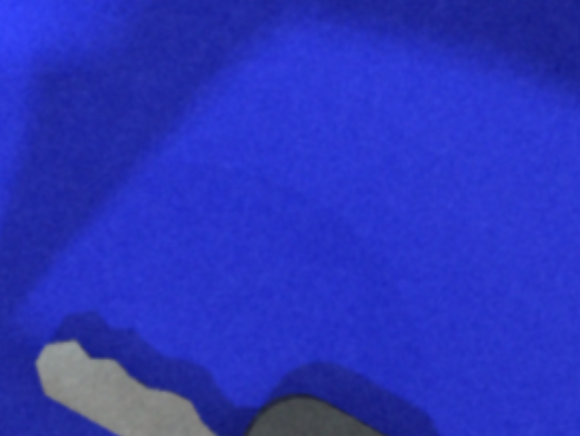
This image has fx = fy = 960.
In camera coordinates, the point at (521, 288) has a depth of 12.7 cm.
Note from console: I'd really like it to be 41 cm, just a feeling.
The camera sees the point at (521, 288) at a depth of 12.7 cm.
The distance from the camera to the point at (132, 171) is 12.3 cm.
